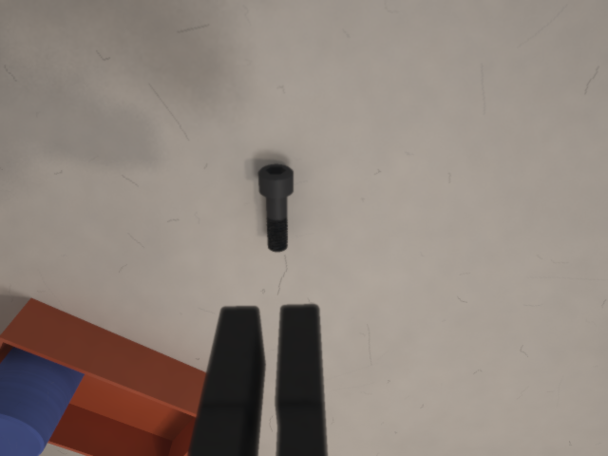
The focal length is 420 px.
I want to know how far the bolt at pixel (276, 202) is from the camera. 7.3 in.
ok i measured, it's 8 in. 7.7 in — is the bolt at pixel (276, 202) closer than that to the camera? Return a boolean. False
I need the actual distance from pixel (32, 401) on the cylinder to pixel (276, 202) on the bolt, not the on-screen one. 6.5 in.
